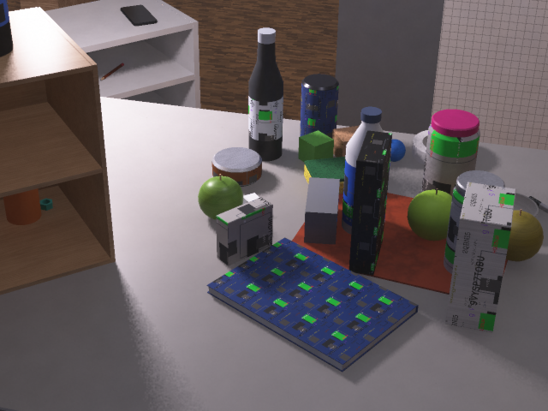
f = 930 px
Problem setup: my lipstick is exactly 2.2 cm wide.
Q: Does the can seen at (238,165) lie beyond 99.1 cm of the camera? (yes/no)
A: yes
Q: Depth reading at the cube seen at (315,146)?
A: approximately 159.4 cm
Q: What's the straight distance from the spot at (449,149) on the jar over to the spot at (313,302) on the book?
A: approximately 35.8 cm
